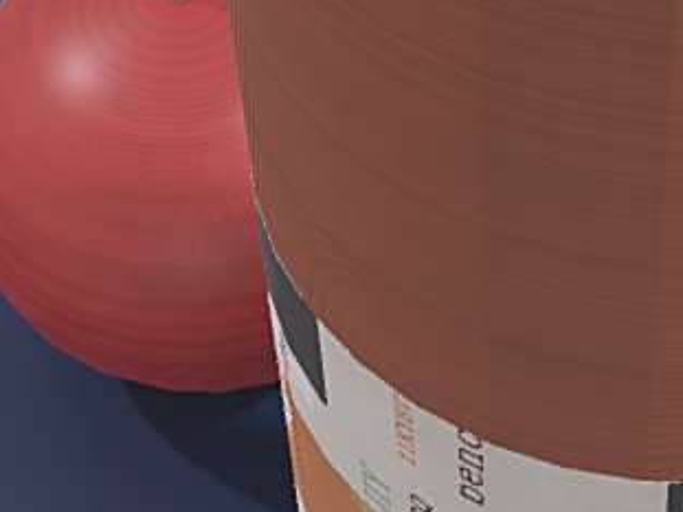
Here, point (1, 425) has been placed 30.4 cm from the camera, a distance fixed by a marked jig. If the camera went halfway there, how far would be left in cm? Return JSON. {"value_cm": 15.2}
